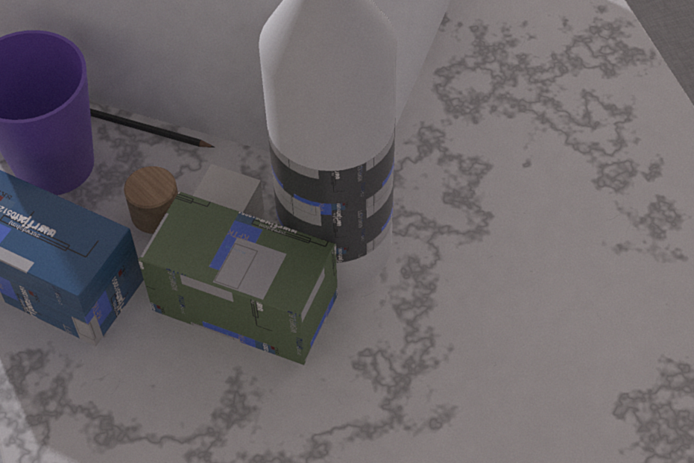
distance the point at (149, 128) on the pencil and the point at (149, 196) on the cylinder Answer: 9.7 centimetres
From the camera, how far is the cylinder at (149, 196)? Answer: 98.8 centimetres
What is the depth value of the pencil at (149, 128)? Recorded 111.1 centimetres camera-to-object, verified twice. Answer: 111.1 centimetres
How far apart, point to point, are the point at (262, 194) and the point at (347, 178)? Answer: 16.3 centimetres
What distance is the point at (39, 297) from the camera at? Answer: 97.8 centimetres
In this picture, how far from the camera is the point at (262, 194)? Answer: 104.8 centimetres
